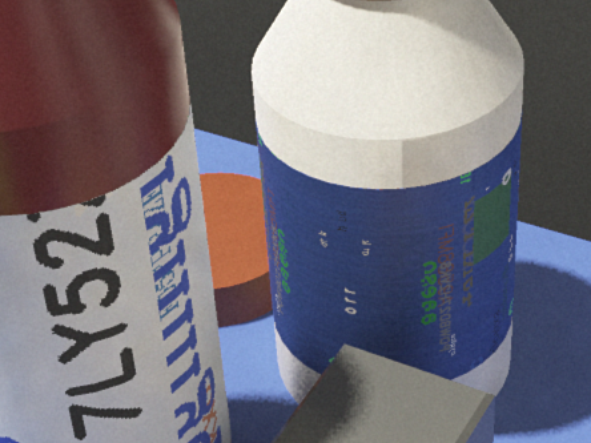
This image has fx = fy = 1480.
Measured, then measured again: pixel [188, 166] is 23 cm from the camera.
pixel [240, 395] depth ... 31 cm
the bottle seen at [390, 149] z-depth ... 25 cm
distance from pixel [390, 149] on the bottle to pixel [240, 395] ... 8 cm
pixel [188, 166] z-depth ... 23 cm
